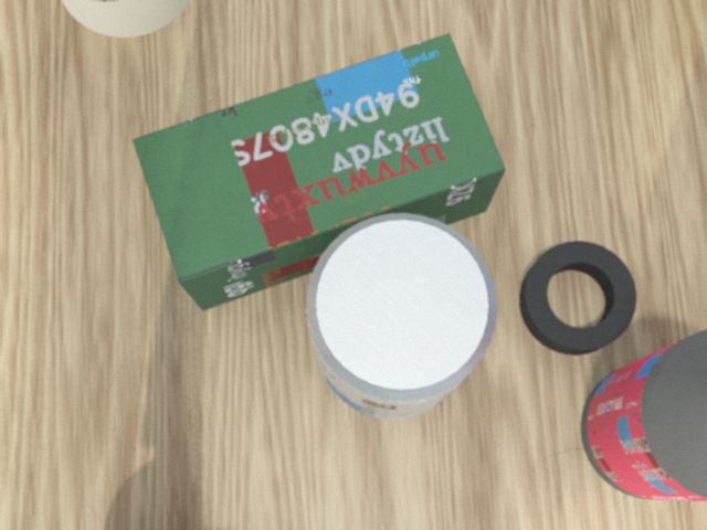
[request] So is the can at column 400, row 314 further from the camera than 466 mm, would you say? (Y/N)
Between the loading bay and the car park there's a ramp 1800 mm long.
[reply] N
